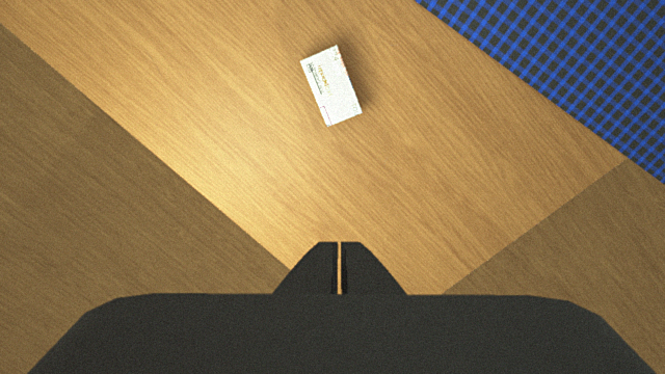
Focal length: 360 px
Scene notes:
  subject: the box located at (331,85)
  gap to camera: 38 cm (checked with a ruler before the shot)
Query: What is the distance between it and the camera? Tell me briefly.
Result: The z-distance from the camera to the box located at (331,85) is 38 cm.
